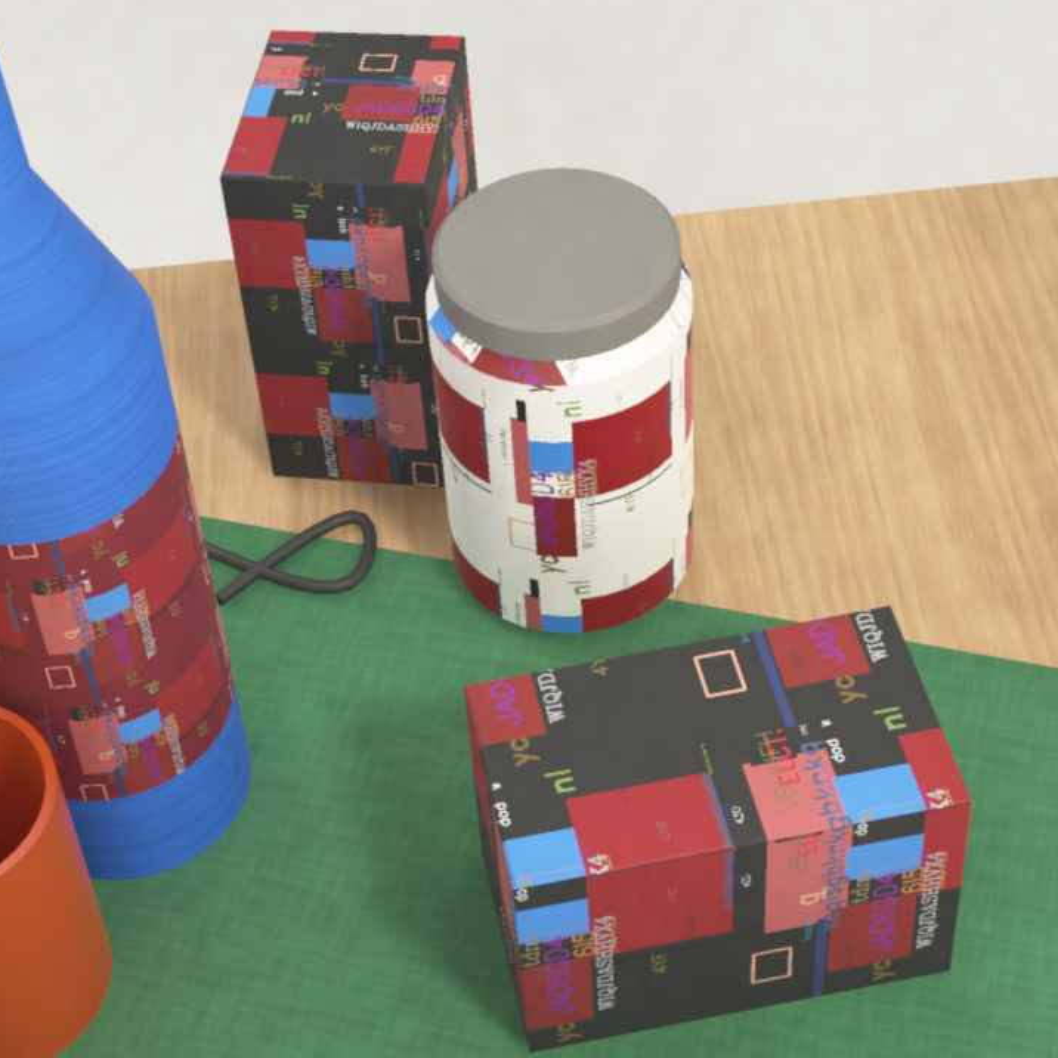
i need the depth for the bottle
61.3 centimeters.
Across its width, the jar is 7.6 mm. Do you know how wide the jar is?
Roughly 7.6 centimeters. The 7.6 mm figure must have the wrong number or unit.
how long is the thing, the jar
14.8 centimeters.
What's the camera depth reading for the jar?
71.3 centimeters.
